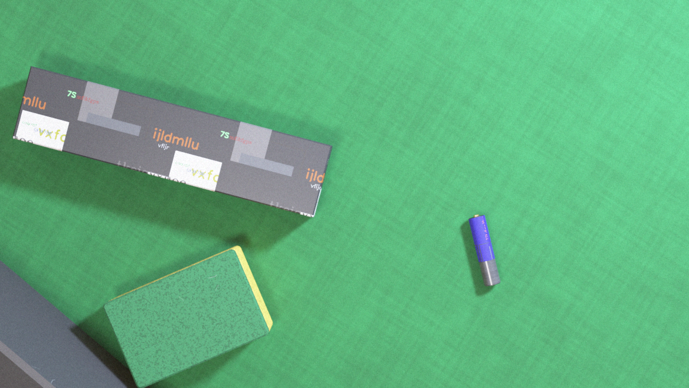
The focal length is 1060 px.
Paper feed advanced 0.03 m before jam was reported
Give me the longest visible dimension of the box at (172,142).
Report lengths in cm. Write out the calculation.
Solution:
Depth ≈ 64.1 cm
Edges: (21, 102), (323, 181)
Size in pixels = √((323 - 21)² + (181 - 102)²) = 312 px
Real size = depth × size in pixels / focal length = 64.1 × 312 / 1060 = 18.9 cm
